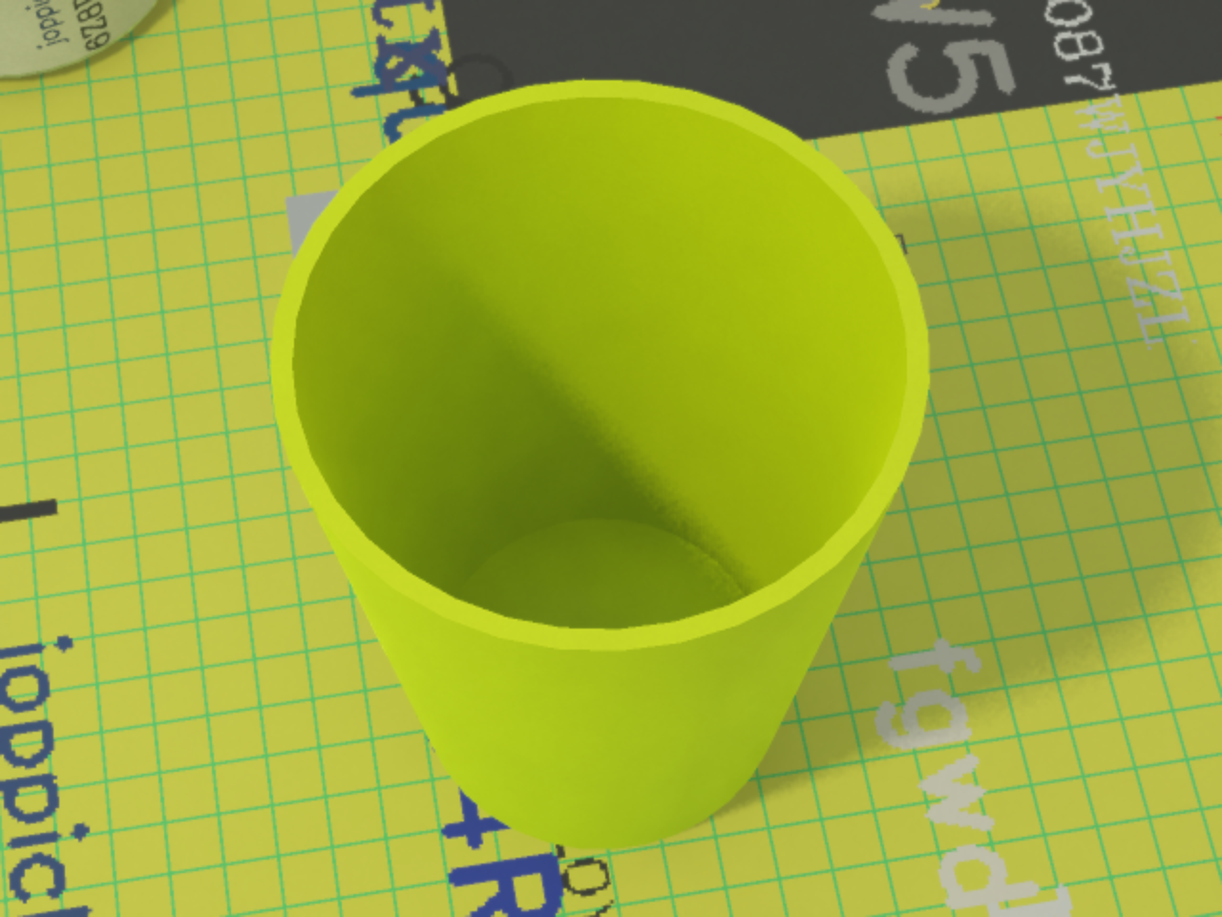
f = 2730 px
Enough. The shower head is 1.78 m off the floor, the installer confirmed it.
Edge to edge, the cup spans 0.09 m.
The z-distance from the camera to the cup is 0.46 m.
